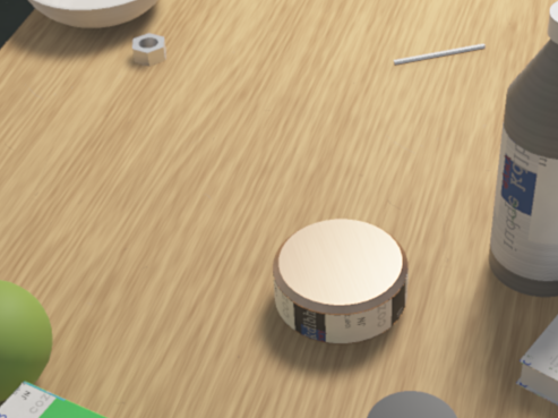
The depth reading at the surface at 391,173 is 80.5 cm.
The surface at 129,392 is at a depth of 66.3 cm.
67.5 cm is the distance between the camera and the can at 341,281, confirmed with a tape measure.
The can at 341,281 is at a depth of 67.5 cm.
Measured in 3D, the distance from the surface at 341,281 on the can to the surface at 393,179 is 14.8 cm.
